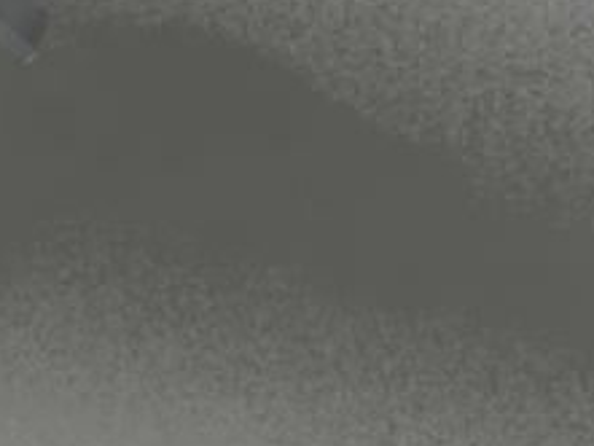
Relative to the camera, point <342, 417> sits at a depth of 14.8 centimetres.
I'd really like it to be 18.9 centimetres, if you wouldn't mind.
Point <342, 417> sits 14.8 centimetres from the camera.
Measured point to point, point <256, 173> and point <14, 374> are 4.2 centimetres apart.
